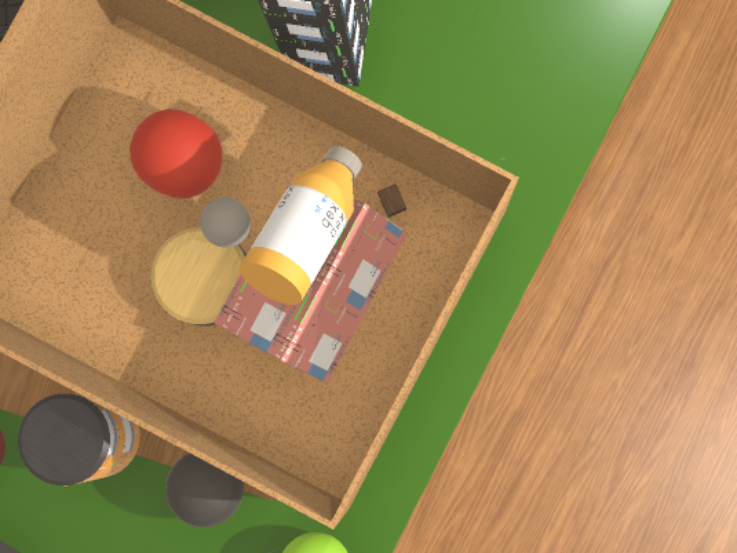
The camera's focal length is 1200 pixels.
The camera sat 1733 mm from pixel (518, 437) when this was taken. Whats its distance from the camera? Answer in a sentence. The camera is 1733 mm from pixel (518, 437).
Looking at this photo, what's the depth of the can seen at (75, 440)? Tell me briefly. 981 mm.
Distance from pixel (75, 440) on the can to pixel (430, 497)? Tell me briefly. Straight line: 839 mm.
